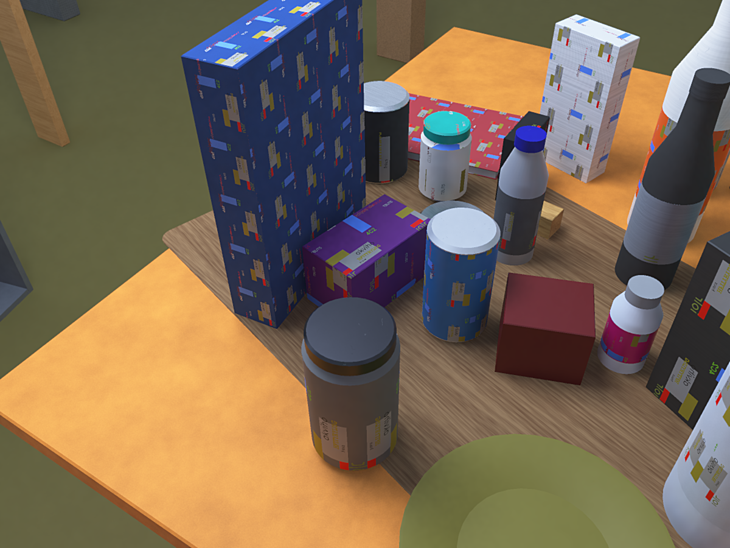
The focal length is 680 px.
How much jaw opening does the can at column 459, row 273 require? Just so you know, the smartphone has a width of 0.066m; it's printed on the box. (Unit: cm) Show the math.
Depth: about 62.3 cm
Opposite edges: (424, 270), (493, 279)
Size in pixels = sqrt((493 - 424)^2 + (279 - 270)^2) = 70 px
Actual size = depth * size in pixels / focal length = 62.3 * 70 / 680 = 6.4 cm
